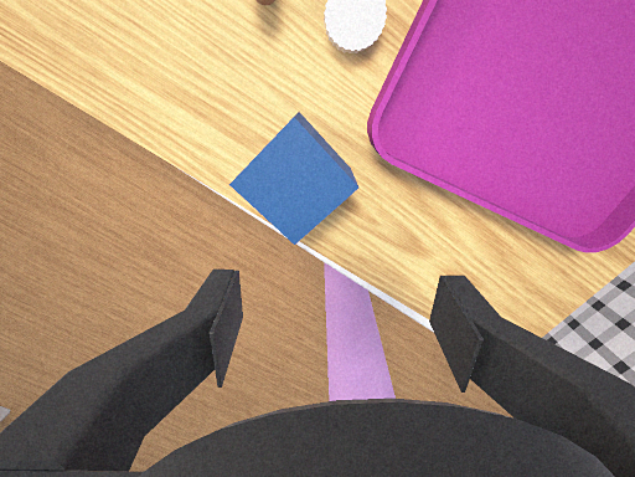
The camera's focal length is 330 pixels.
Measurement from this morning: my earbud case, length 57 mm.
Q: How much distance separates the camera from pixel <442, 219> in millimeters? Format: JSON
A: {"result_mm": 268}
